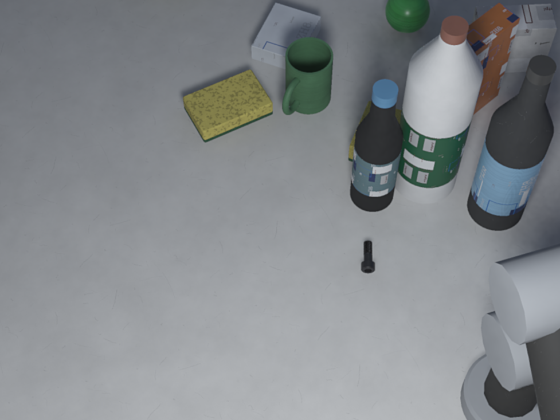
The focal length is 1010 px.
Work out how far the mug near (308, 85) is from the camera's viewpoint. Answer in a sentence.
Seen from the camera, the mug near (308, 85) lies at a depth of 139.8 cm.
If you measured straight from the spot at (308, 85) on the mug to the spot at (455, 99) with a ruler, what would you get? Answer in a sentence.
As the crow flies, the spot at (308, 85) on the mug to the spot at (455, 99) is 27.9 cm.
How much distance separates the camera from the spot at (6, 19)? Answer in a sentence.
The camera sees the spot at (6, 19) at a depth of 155.3 cm.
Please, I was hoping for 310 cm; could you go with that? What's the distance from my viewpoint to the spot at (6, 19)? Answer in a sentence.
Measured from the camera, the spot at (6, 19) is 155.3 cm away.
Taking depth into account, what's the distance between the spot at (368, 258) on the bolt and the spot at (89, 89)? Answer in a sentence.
The Euclidean distance from the spot at (368, 258) on the bolt to the spot at (89, 89) measures 48.9 cm.
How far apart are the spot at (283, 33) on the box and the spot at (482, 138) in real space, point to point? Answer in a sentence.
The segment joining the spot at (283, 33) on the box and the spot at (482, 138) has a length of 33 cm.
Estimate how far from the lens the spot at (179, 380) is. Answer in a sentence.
Relative to the camera, the spot at (179, 380) sits at a depth of 124.9 cm.
